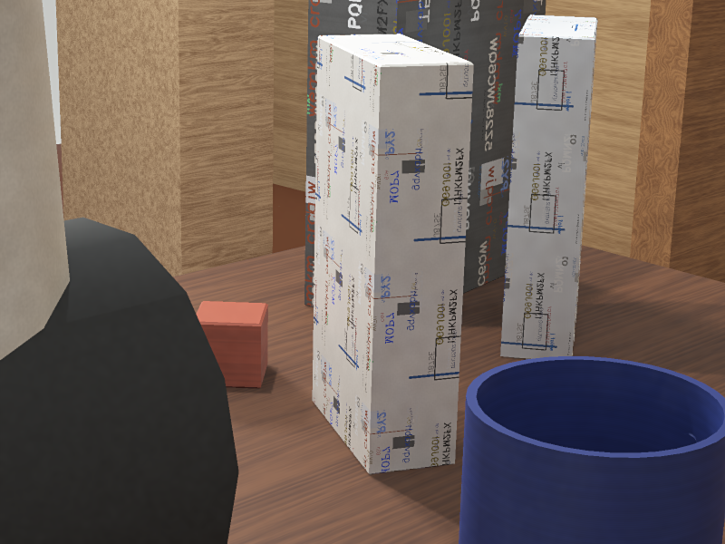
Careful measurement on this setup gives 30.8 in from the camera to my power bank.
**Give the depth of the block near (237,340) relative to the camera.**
~27.1 in

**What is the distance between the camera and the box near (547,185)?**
~28.2 in

